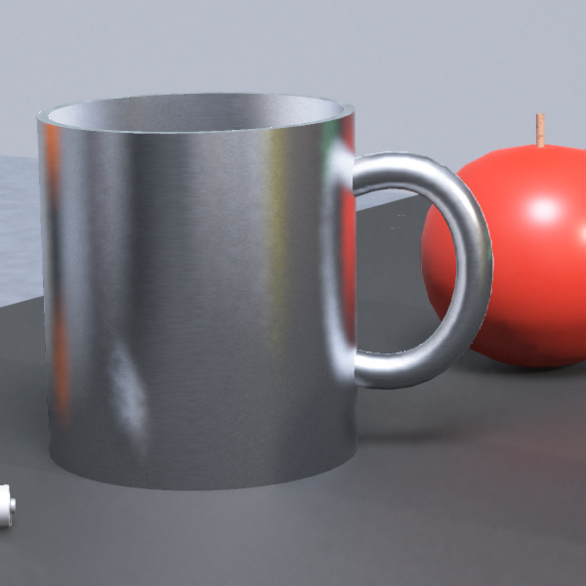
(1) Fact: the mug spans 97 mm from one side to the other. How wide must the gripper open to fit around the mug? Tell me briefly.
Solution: 97 mm, as you mentioned.
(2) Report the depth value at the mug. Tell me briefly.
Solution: The camera is 475 mm from the mug.
